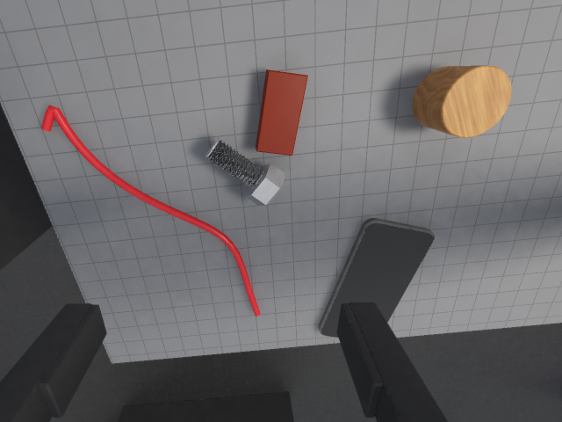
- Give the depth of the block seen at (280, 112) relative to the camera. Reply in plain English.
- The camera is 22.9cm from the block seen at (280, 112).
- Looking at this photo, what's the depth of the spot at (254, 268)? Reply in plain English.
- 30.7cm.
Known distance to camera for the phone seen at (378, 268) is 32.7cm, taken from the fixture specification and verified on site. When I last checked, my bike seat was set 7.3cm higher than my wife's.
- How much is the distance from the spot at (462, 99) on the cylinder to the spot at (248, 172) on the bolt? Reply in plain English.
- It comes to 16.1cm.
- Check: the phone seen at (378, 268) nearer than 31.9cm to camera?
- No
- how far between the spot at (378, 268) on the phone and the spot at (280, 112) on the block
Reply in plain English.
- Straight line: 19.2cm.
